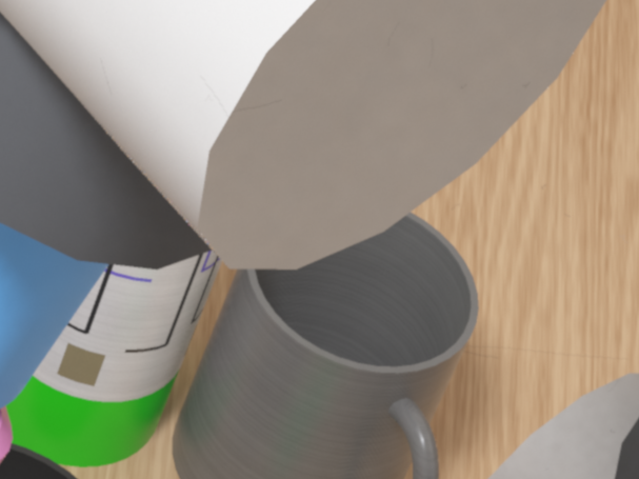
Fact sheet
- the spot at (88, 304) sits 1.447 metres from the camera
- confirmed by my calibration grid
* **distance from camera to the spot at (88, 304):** 1.447 metres
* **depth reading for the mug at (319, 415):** 1.454 metres
